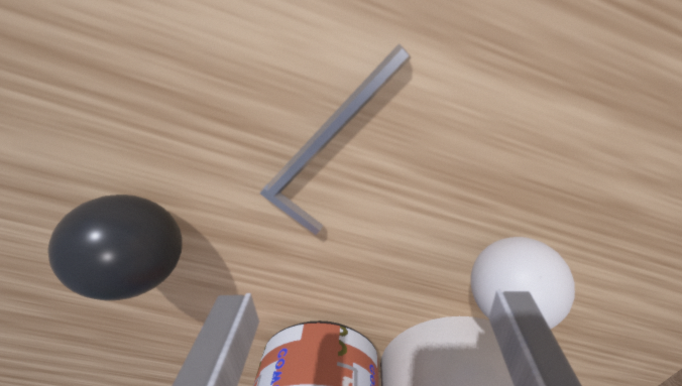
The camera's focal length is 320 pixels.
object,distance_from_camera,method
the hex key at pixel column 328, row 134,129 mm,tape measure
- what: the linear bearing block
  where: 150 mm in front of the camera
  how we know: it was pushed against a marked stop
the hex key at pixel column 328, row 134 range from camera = 129 mm
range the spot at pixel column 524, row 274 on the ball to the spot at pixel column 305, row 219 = 96 mm
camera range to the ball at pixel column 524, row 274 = 121 mm
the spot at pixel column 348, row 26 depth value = 116 mm
